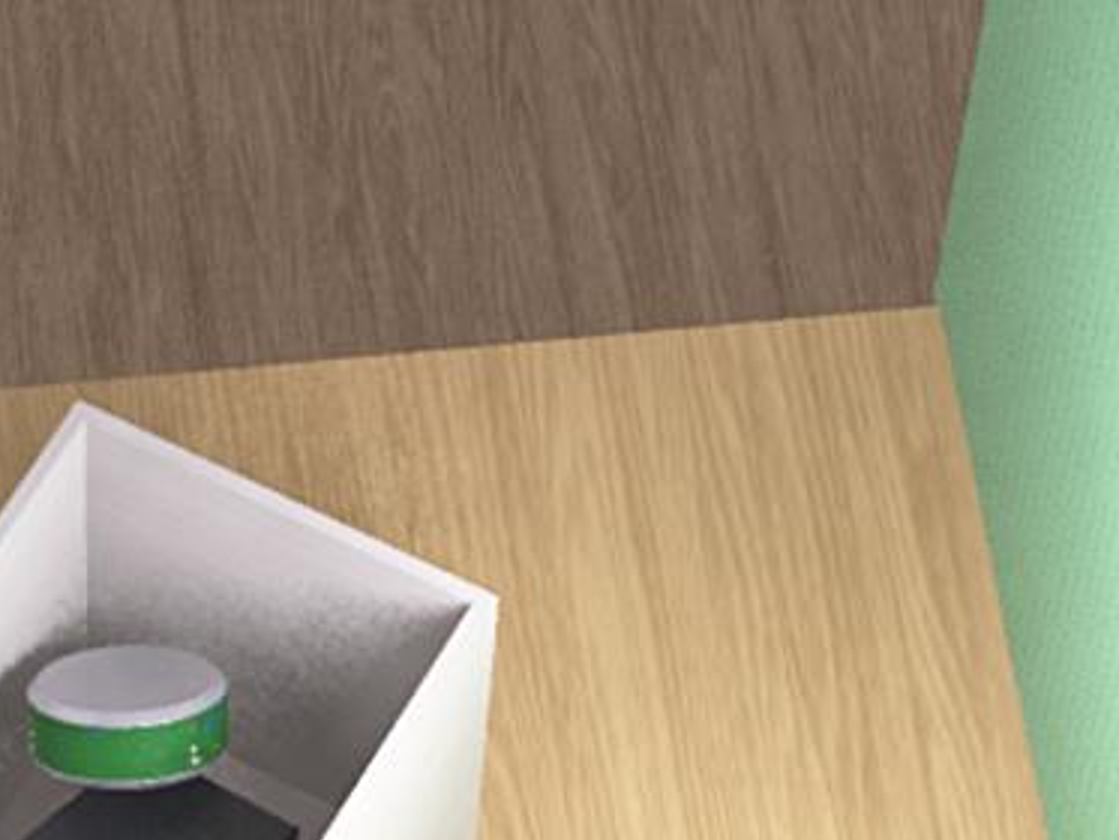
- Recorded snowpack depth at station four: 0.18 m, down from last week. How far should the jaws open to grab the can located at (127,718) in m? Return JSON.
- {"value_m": 0.08}
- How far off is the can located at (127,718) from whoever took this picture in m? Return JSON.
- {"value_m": 2.8}
